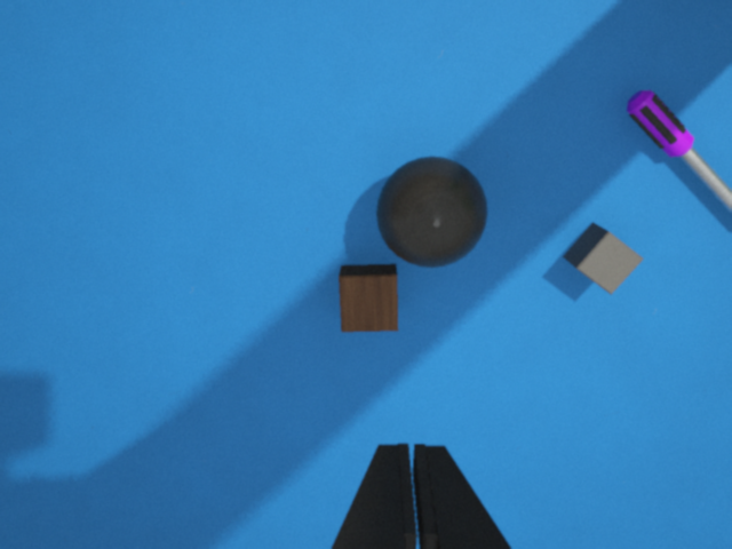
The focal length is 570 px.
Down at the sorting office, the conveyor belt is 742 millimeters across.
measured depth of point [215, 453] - 373 millimeters
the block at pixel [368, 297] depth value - 315 millimeters
